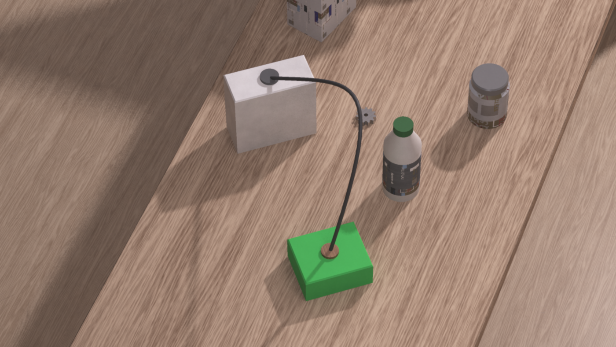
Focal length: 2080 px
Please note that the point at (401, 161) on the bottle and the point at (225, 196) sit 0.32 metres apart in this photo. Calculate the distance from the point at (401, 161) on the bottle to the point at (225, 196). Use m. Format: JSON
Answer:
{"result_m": 0.32}
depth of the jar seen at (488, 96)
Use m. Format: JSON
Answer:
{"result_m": 3.6}
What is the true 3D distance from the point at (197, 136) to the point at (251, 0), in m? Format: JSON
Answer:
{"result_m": 1.22}
